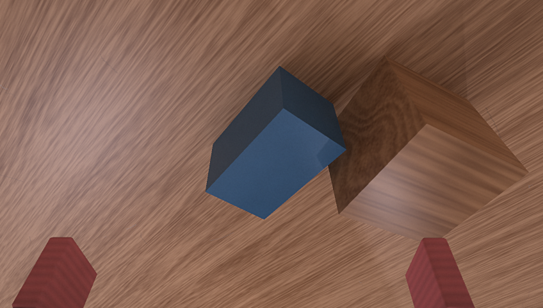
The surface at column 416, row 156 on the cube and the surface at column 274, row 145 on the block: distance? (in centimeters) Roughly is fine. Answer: 5
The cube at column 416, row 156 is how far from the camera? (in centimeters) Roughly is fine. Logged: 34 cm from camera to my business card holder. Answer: 12
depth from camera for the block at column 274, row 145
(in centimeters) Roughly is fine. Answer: 14
